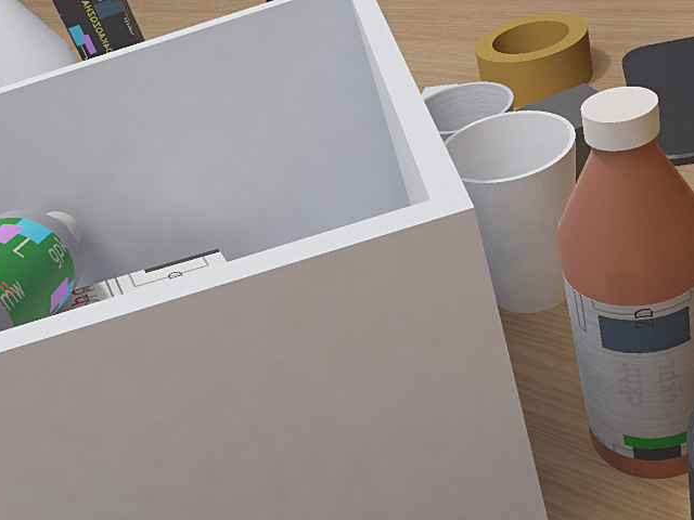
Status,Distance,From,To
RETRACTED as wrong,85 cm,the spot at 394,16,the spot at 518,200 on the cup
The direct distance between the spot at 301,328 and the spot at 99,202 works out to 33 cm.
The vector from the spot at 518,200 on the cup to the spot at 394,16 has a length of 69 cm.
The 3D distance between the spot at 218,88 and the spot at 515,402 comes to 31 cm.
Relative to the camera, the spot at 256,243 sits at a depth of 59 cm.
